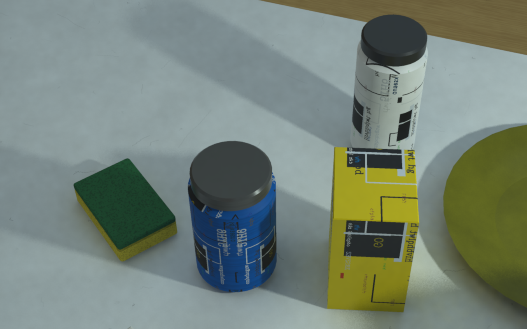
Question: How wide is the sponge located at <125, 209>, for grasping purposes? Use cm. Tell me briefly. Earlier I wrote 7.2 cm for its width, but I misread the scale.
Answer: In reality, the sponge located at <125, 209> is 6.2 cm wide.

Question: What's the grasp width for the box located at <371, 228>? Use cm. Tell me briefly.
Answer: For the box located at <371, 228>, the width is 6.7 cm.

